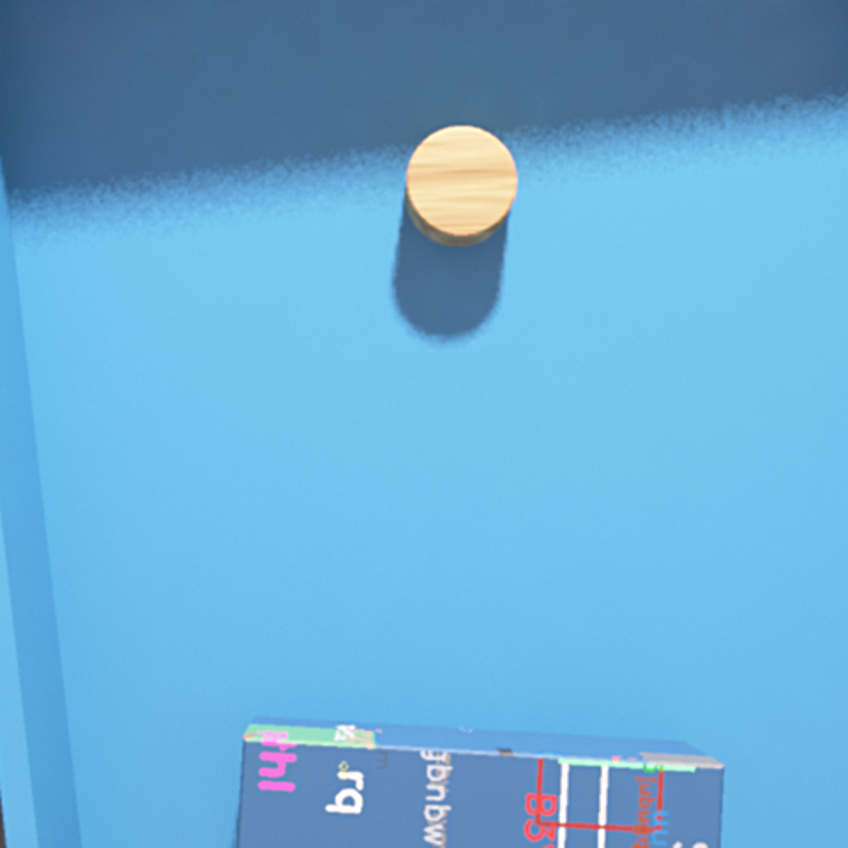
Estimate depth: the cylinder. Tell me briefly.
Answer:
Roughly 56.2 cm.
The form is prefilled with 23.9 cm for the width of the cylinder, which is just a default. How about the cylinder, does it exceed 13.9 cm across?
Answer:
no
